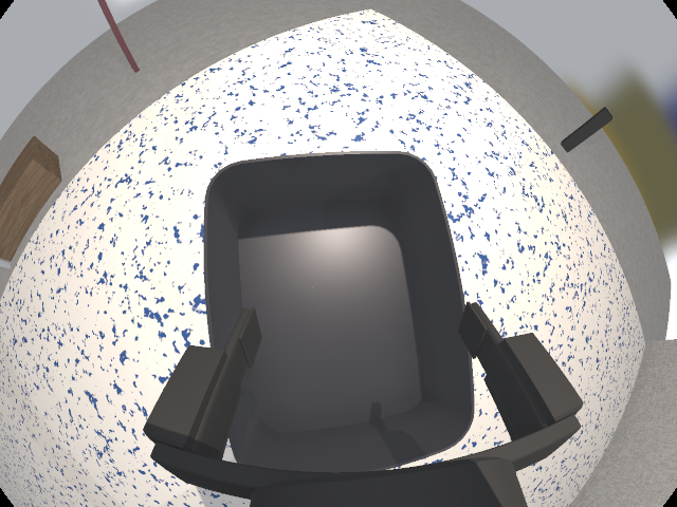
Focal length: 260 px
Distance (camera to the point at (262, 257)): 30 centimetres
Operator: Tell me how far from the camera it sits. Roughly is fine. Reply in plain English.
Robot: That's 30 centimetres.
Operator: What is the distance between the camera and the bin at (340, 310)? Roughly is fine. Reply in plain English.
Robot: Depth: 30 centimetres.
